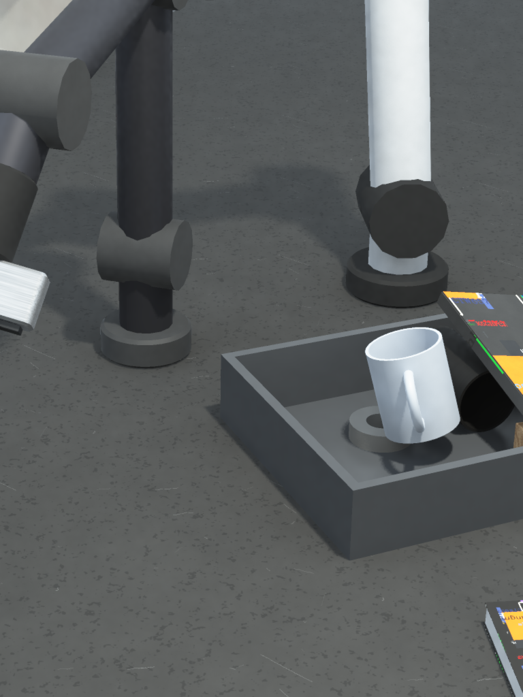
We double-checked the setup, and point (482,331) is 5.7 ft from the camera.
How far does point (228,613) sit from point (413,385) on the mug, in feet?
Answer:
1
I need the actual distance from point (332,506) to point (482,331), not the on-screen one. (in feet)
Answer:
1
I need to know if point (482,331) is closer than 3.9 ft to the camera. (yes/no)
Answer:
no
